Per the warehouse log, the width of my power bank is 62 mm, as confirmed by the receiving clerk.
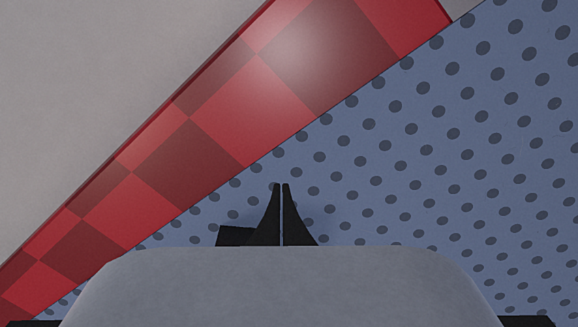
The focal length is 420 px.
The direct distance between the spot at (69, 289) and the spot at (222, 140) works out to 191 mm.
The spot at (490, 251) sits 308 mm from the camera.
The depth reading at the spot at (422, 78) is 244 mm.
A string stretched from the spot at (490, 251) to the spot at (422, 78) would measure 150 mm.
